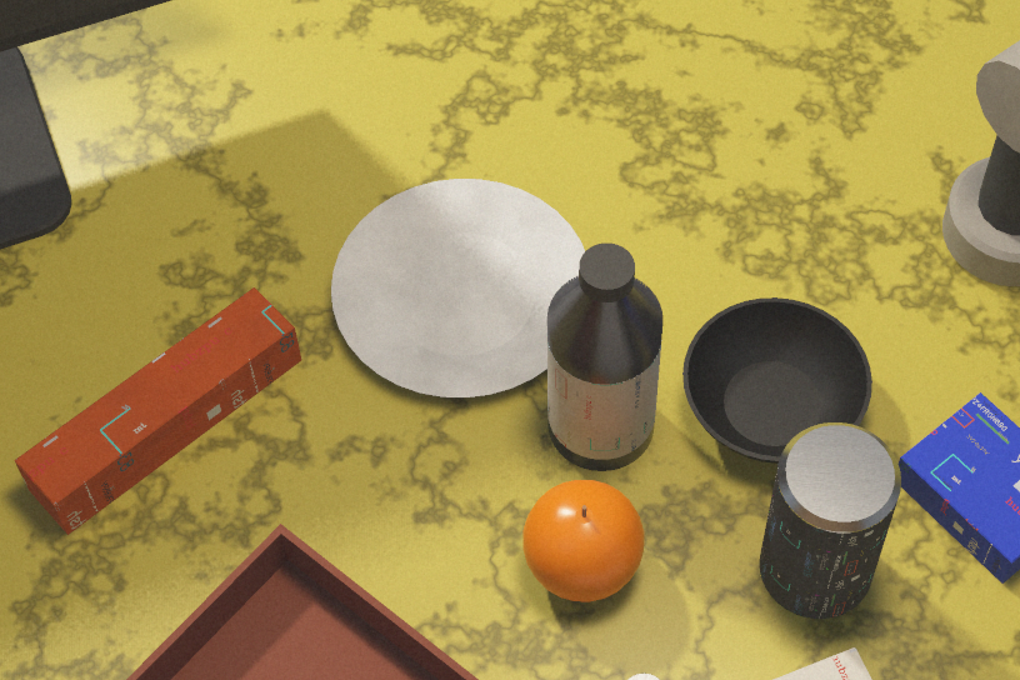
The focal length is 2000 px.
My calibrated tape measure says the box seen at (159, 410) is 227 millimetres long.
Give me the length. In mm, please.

227 millimetres

